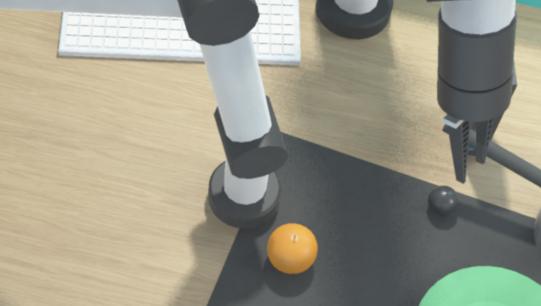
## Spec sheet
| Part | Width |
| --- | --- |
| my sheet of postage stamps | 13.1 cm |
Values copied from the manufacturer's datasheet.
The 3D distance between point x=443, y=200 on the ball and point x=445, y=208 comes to 1.1 cm.
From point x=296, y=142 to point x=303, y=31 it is 20.4 cm.
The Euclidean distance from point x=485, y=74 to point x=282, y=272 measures 50.3 cm.
